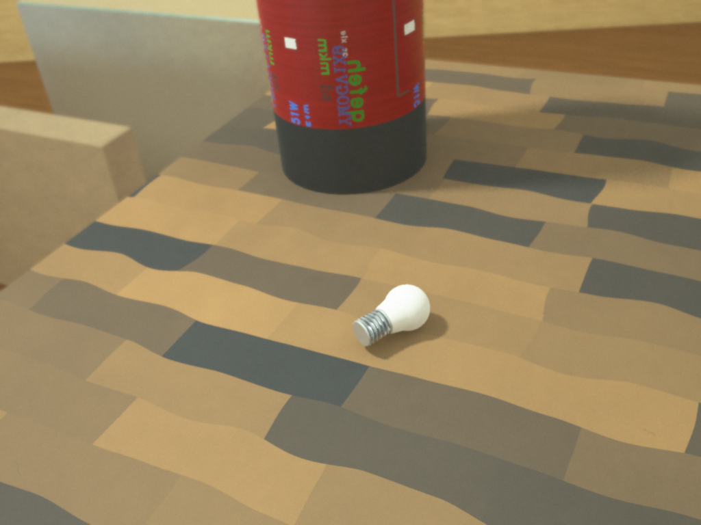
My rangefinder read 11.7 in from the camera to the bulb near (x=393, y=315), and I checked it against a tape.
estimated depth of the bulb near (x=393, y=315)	11.7 in
